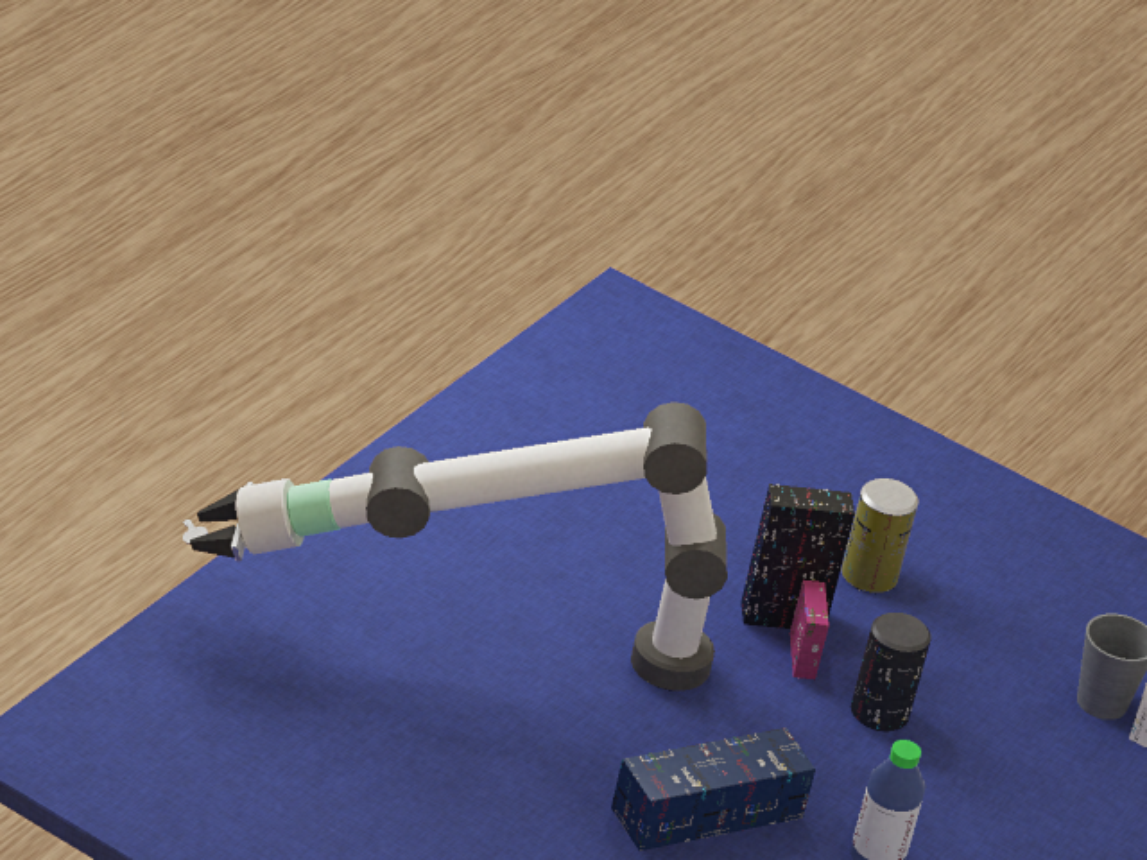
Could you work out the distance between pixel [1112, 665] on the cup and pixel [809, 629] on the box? 0.34 meters.
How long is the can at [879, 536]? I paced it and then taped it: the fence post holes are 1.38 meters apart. 0.13 meters.
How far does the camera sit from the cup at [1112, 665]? 4.55 meters.
